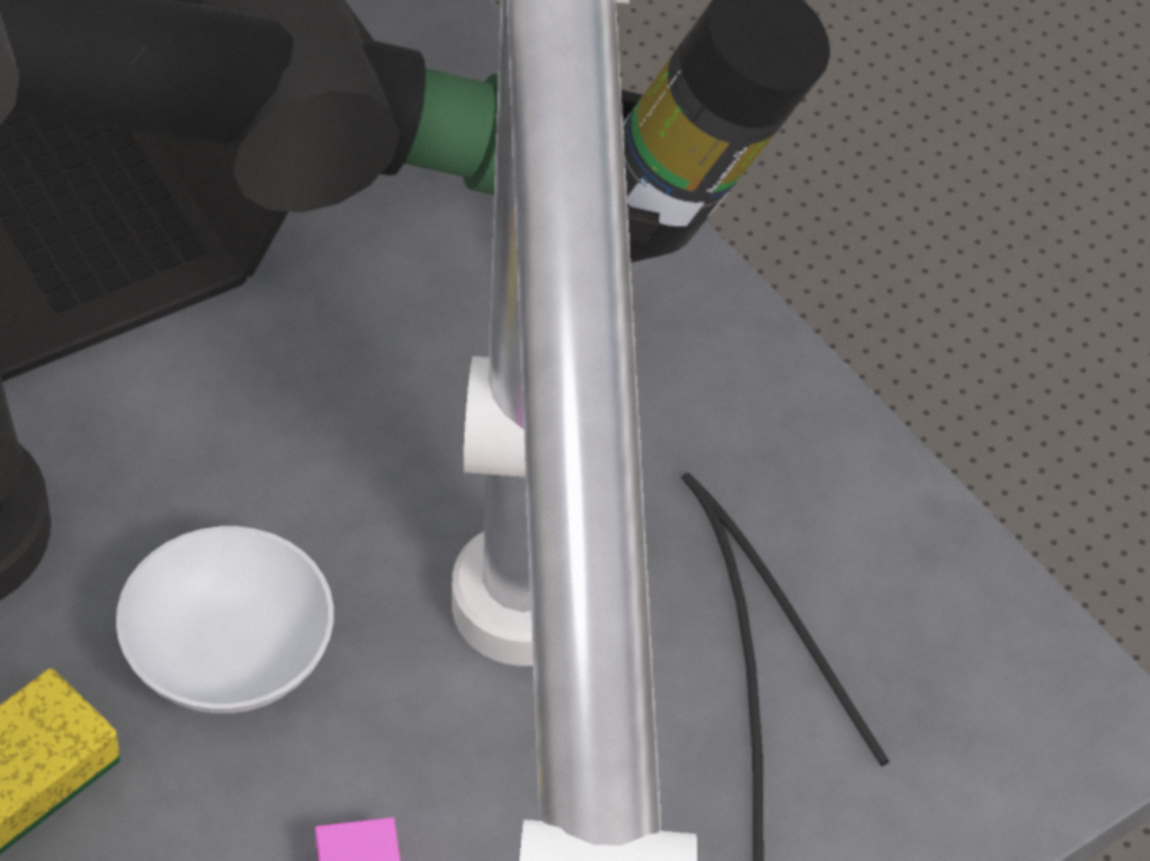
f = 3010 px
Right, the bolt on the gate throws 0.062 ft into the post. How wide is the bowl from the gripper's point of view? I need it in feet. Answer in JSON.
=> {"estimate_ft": 0.4}
